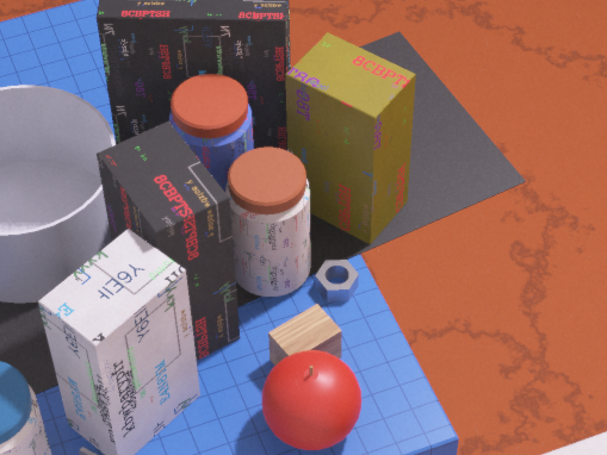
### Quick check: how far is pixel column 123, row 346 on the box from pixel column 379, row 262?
116 centimeters

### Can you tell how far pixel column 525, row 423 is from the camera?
205.8 centimeters

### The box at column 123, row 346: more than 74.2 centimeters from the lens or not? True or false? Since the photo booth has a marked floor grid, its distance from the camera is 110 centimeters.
true

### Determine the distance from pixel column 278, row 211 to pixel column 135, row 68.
18 centimeters

